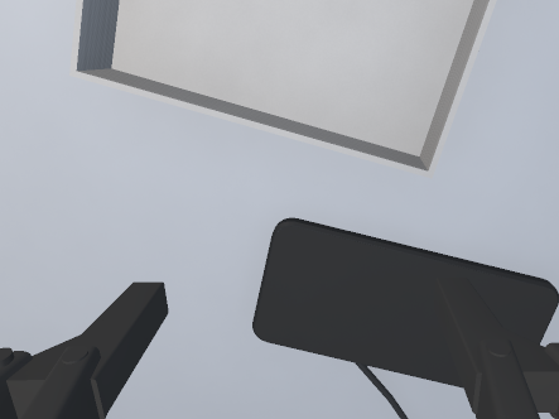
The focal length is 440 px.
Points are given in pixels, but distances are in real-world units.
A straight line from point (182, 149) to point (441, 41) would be 5.3 inches long.
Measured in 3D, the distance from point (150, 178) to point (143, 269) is 2.1 inches.
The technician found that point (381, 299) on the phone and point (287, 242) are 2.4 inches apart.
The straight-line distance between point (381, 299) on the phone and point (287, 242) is 2.4 inches.
